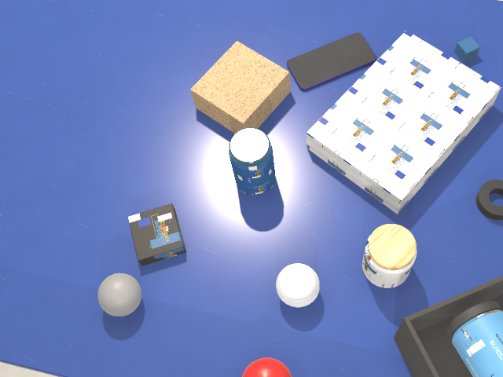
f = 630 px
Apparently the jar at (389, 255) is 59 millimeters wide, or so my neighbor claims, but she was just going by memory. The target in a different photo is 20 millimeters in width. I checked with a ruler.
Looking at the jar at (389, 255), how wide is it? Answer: 71 millimeters
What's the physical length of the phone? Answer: 155 millimeters
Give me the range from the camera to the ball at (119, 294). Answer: 950 millimeters
